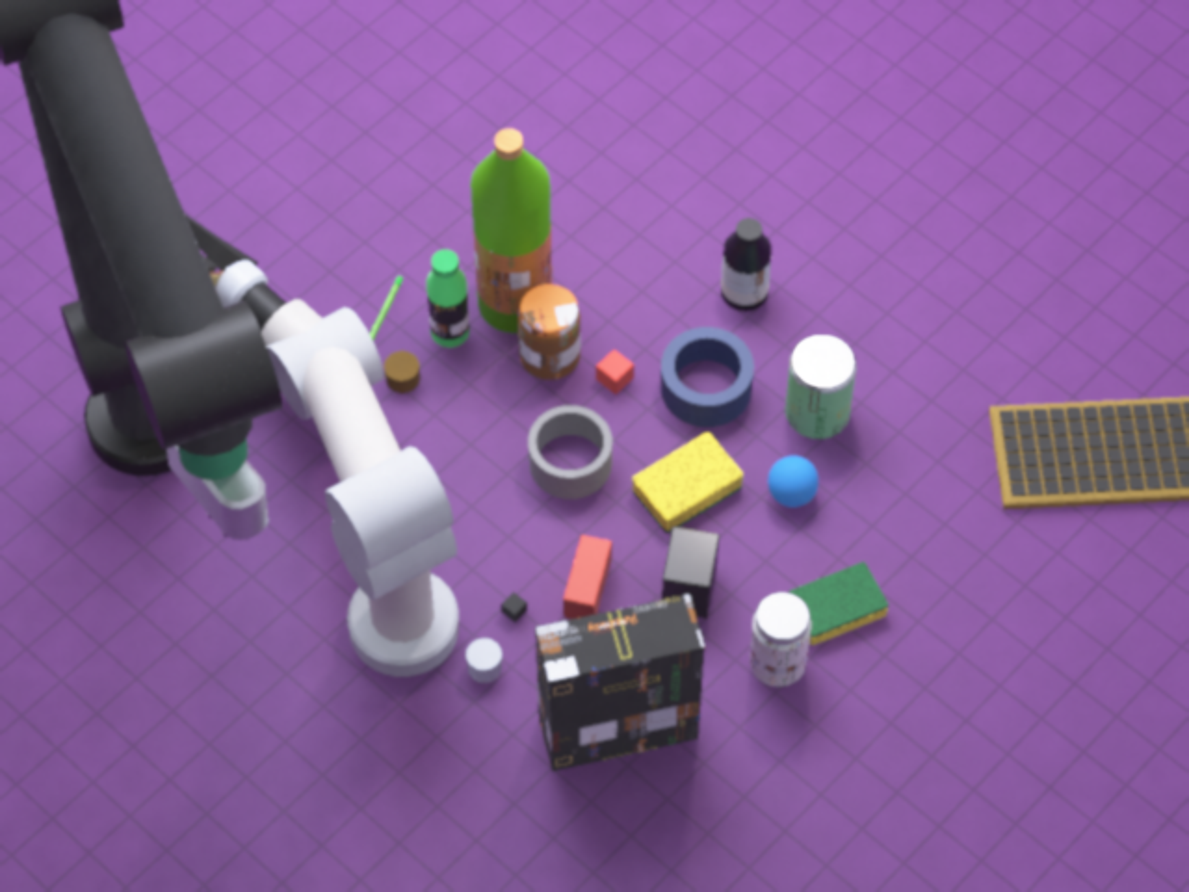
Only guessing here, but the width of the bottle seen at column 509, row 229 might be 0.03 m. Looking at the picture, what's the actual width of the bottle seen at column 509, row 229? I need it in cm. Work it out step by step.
Distance from the camera ≈ 333.4 cm
Opposite edges: (474, 232), (550, 228)
Size in pixels = √((550 − 474)² + (232 − 228)²) = 76 px
Focal length ≈ 3010 px
Actual size = distance from the camera × size in pixels / focal length = 333.4 × 76 / 3010 = 8.4 cm
